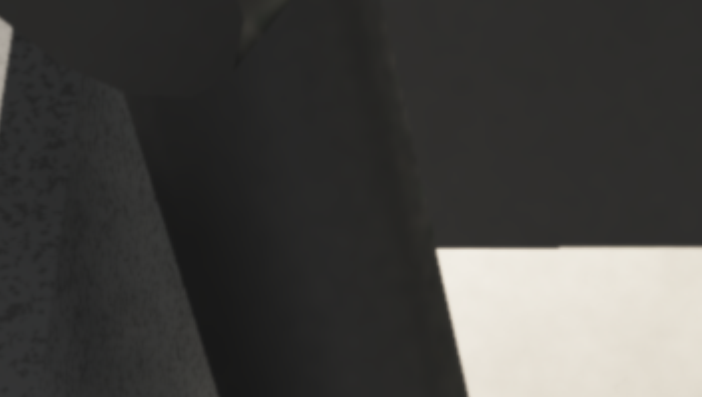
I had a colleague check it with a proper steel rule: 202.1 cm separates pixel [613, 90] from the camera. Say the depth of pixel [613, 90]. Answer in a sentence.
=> The z-distance from the camera to pixel [613, 90] is 202.1 cm.
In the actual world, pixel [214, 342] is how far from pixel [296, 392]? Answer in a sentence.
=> Measured point to point, pixel [214, 342] and pixel [296, 392] are 3.1 cm apart.
